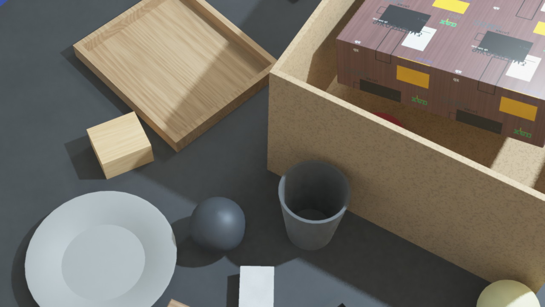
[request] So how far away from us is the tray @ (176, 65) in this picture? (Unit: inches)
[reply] ~36.9 inches
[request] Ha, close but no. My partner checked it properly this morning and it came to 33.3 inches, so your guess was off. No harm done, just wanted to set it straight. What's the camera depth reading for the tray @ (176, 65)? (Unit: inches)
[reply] 33.3 inches
